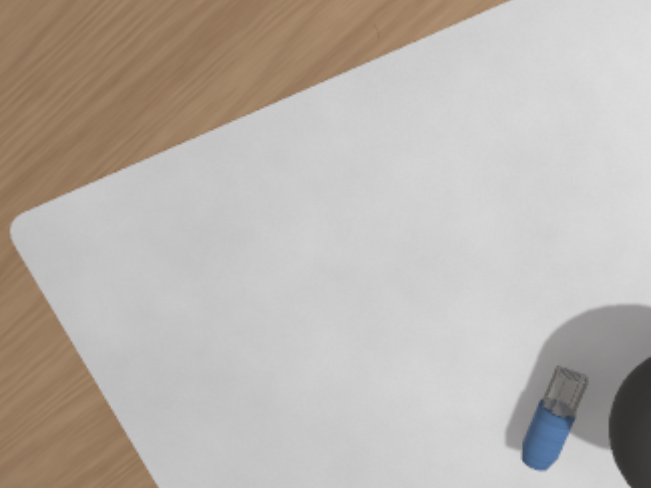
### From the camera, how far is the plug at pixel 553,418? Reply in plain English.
It's roughly 13.5 inches from the lens.

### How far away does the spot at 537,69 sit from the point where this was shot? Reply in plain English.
Close to 12.5 inches.

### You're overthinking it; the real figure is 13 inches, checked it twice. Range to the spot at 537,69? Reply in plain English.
The depth is 13 inches.

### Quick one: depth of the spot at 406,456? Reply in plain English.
It's 15.4 inches away.

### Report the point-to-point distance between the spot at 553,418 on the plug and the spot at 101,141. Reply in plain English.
Straight line: 7.7 inches.

